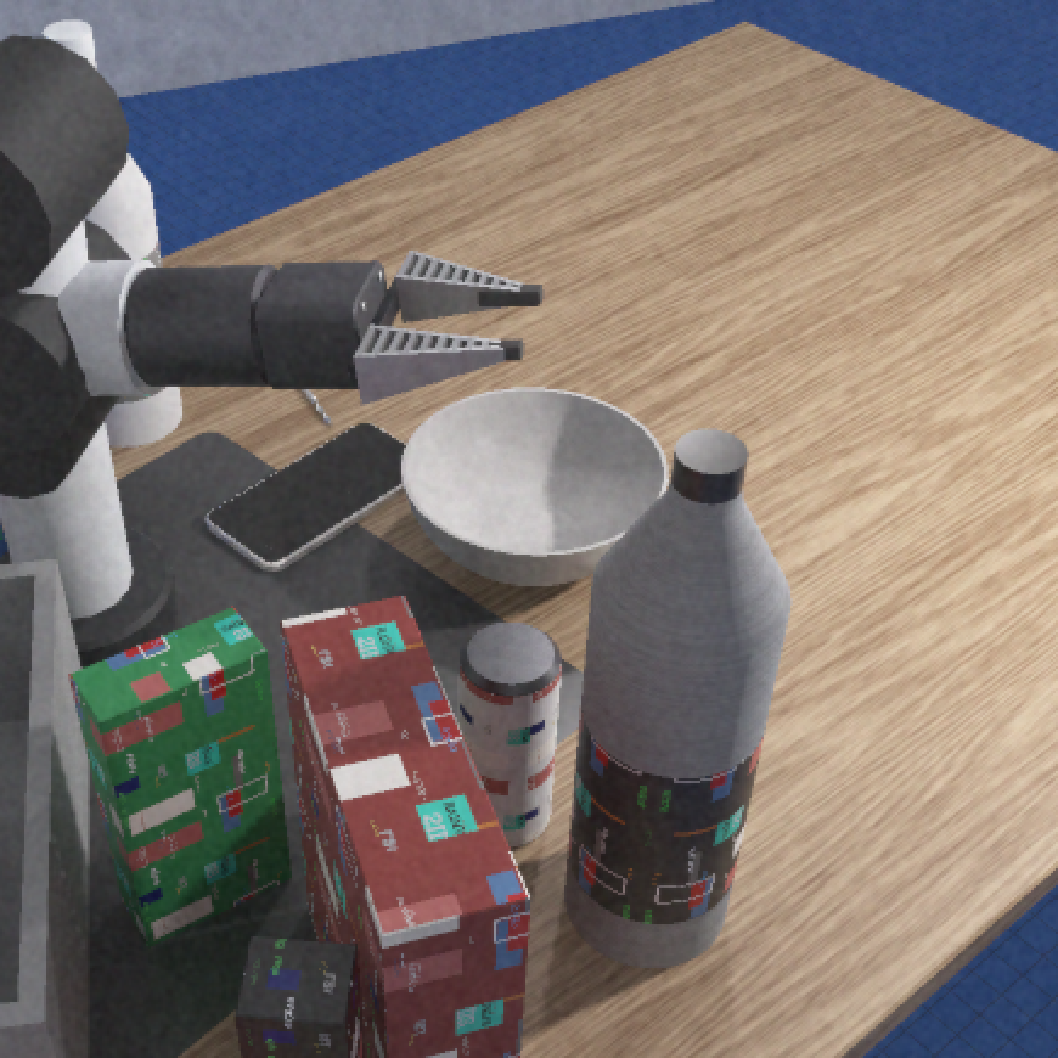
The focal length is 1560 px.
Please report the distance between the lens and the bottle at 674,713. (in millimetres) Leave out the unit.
687

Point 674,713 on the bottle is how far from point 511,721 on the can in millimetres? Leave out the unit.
133

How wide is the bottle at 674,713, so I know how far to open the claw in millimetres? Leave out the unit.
84

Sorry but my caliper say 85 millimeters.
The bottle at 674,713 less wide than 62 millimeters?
No

